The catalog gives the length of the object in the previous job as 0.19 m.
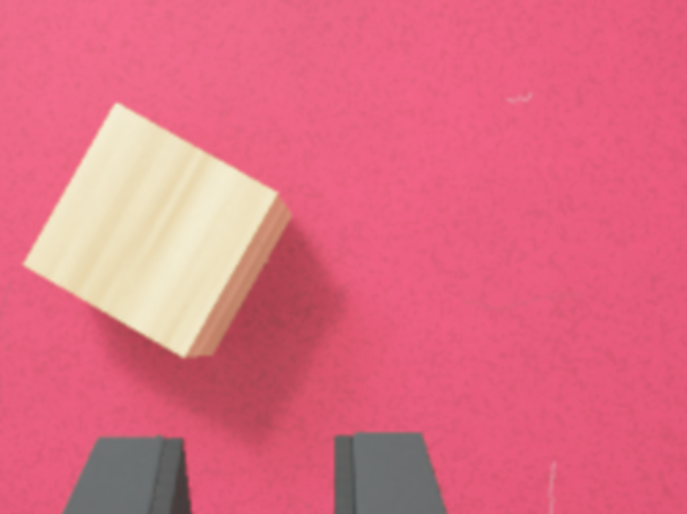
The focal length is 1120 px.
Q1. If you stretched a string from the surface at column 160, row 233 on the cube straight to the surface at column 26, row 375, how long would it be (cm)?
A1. Approx. 6.4 cm.

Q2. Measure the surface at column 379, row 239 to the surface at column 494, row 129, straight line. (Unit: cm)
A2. Approx. 3.8 cm.

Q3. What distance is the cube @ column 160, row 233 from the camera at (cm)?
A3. Approx. 23.3 cm.

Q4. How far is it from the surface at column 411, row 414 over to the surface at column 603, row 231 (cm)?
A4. Approx. 6.4 cm.

